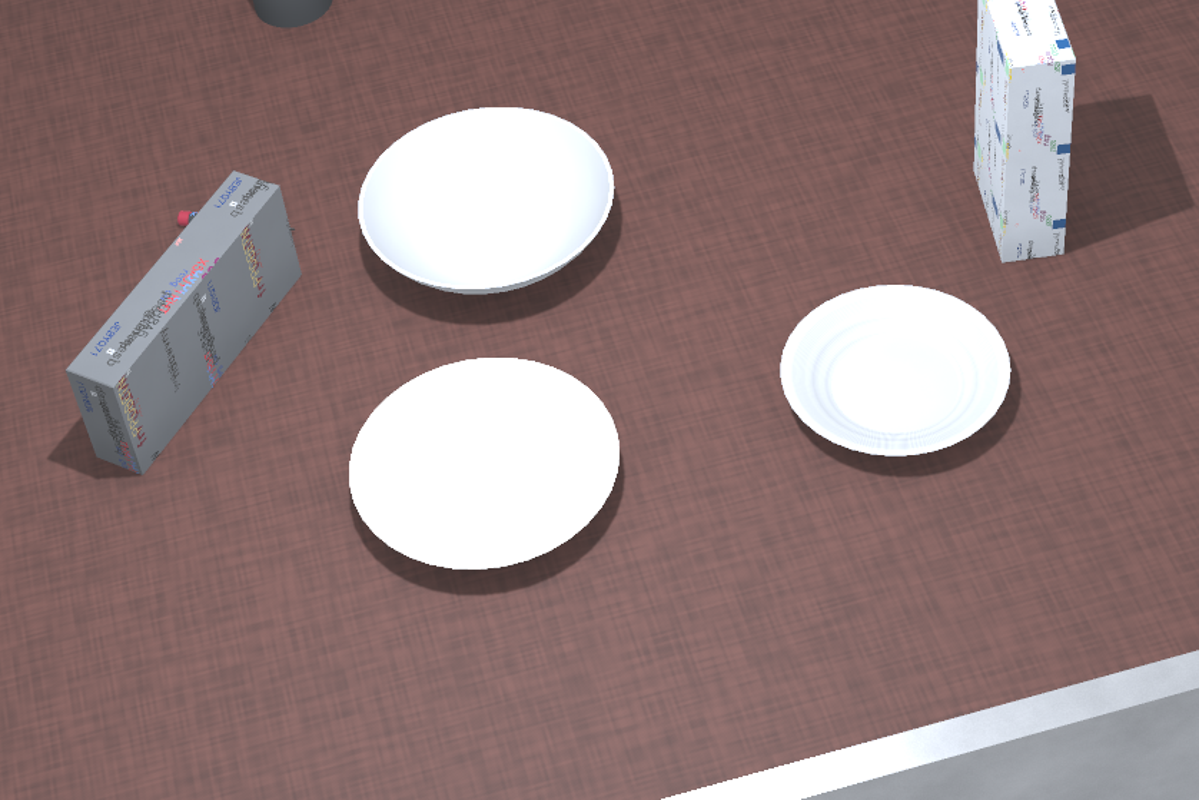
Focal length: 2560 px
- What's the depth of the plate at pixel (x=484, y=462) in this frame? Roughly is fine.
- 161 cm.
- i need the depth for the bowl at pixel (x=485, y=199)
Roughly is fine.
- 177 cm.
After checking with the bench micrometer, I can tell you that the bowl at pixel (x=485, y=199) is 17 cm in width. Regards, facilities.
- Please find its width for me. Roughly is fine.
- 17 cm.
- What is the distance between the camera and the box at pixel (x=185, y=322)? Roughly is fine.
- 162 cm.
